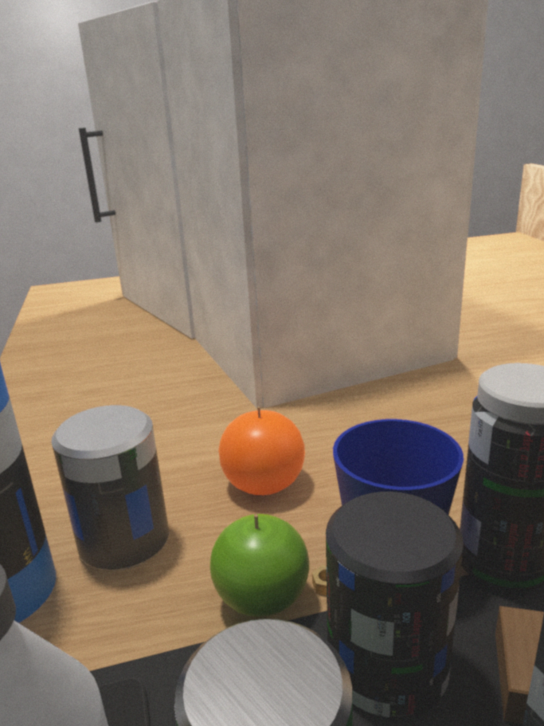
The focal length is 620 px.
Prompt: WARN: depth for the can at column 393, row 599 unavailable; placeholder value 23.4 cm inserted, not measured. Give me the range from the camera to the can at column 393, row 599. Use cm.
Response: 31.3

